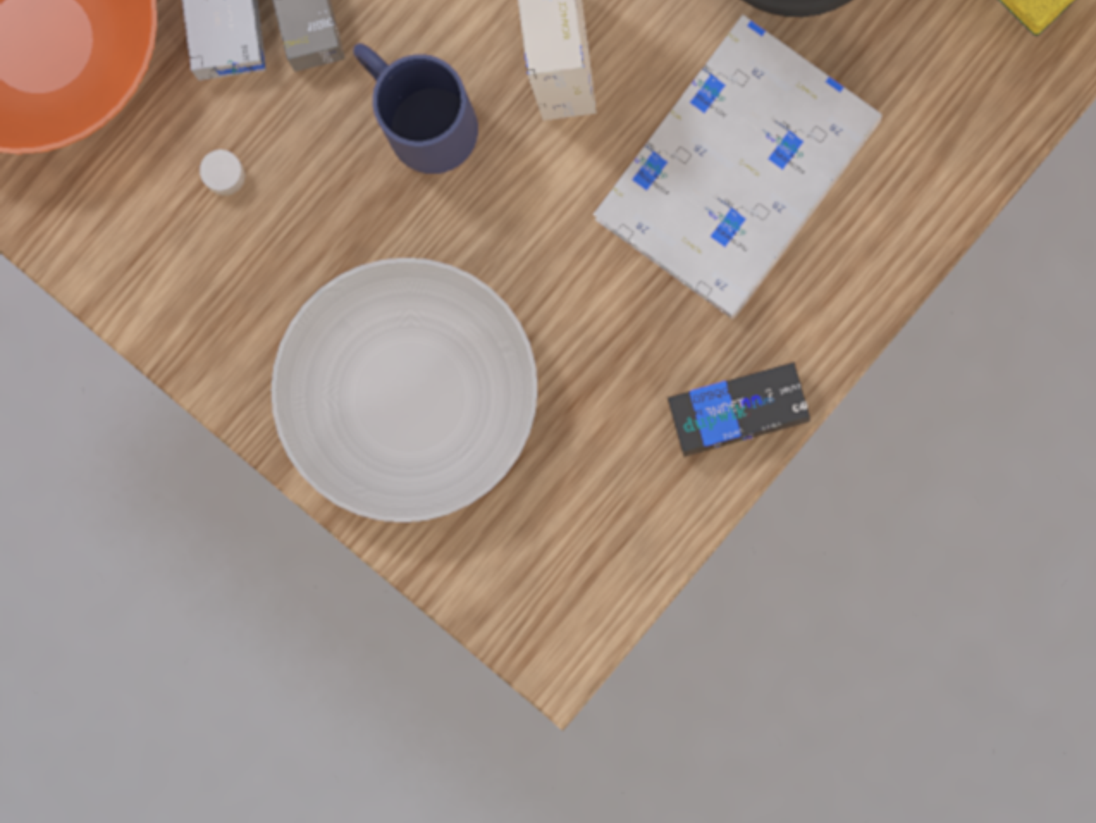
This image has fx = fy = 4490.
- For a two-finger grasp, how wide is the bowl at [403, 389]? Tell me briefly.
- Looks like 18cm.
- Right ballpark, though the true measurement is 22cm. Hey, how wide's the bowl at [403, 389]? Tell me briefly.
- 22cm, as you mentioned.
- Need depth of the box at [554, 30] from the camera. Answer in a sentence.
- It's 365cm away.
